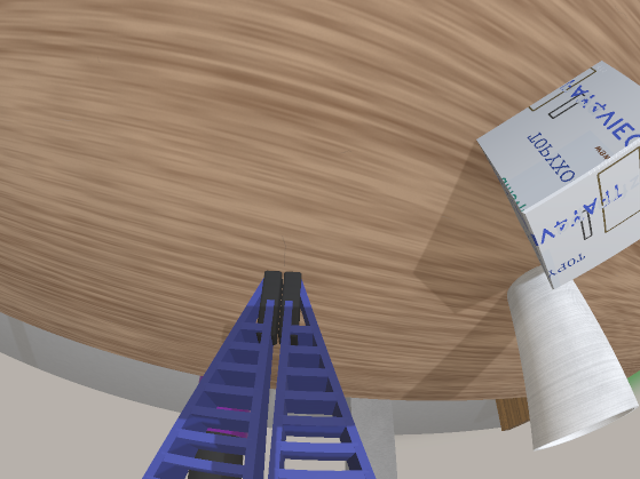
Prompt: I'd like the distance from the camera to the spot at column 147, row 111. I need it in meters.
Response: 0.119 m.

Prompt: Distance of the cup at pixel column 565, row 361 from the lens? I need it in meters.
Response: 0.144 m.

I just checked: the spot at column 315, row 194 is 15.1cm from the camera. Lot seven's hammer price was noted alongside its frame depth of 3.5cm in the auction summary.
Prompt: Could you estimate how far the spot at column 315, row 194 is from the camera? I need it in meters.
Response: 0.151 m.

